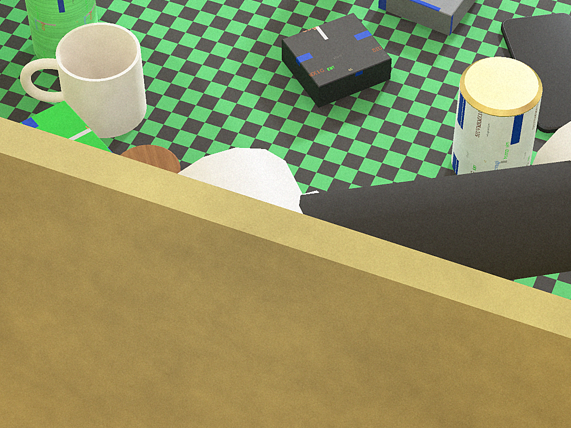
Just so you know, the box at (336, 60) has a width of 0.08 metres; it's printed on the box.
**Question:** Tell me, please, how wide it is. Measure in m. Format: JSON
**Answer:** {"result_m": 0.08}

